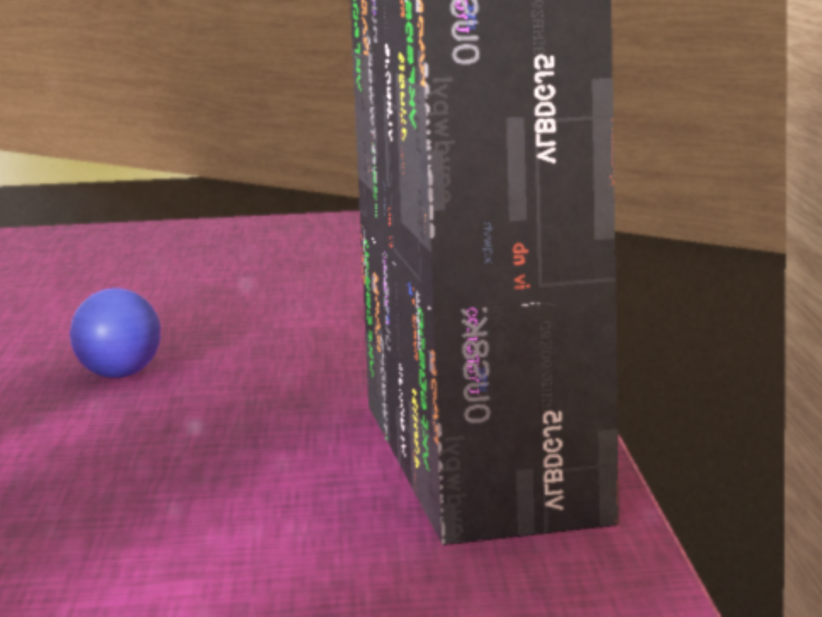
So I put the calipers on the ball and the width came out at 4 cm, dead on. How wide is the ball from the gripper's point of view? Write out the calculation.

True size ≈ 4.0 cm, as given
No estimate is needed, so the answer is 4.0 cm.
